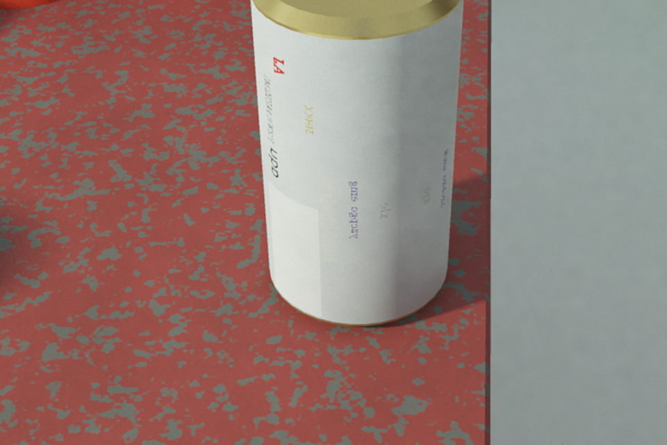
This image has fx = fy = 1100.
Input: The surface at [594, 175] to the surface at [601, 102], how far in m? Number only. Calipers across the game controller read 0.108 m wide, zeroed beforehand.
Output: 0.22
